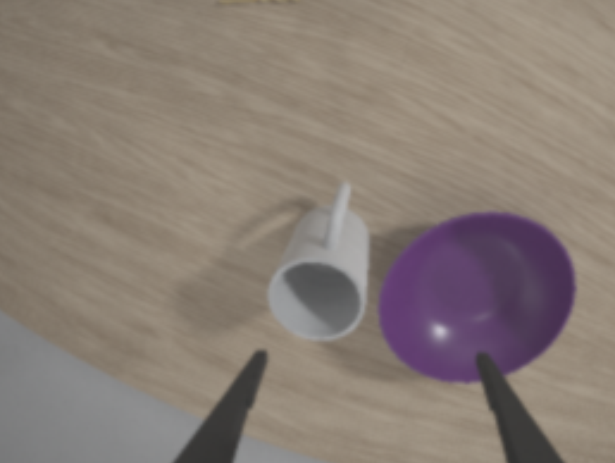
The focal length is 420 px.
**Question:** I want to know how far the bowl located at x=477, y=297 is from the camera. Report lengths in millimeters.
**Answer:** 364

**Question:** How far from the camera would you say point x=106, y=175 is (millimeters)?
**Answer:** 383

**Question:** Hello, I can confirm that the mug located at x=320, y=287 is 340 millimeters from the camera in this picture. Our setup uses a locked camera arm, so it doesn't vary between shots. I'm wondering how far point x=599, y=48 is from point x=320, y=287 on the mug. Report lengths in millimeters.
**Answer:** 303

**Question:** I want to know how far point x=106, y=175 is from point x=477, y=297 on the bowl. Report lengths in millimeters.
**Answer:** 365

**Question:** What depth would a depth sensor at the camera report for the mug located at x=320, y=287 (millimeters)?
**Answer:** 340

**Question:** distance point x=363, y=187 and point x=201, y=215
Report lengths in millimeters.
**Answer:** 146

